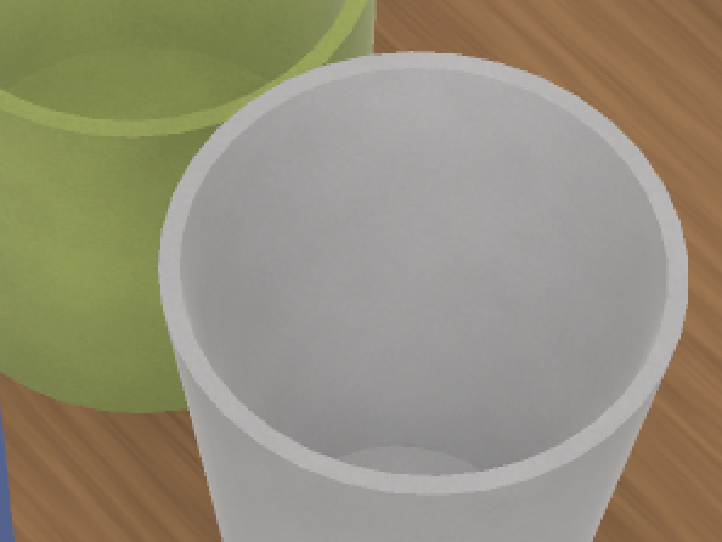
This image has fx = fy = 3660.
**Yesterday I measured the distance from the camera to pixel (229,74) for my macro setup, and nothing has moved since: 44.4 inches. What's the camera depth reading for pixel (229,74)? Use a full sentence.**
The distance from the camera to pixel (229,74) is 44.4 inches.

